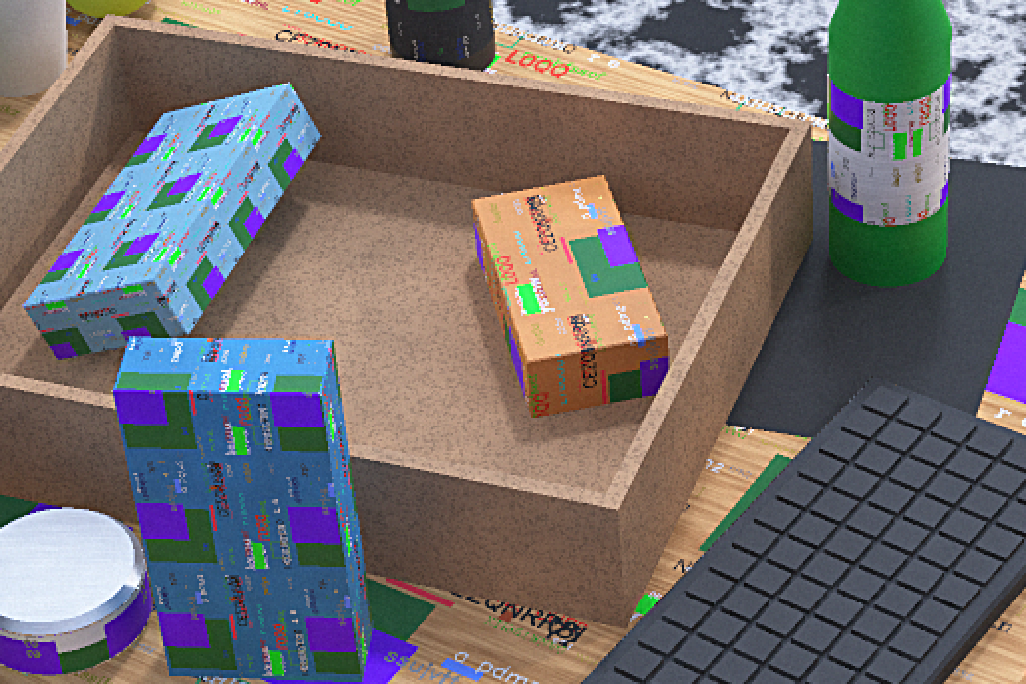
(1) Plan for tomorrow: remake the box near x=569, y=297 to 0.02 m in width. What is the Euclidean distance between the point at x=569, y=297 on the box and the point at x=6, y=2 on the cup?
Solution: approx. 0.4 m
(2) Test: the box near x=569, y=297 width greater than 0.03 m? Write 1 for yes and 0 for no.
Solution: 1
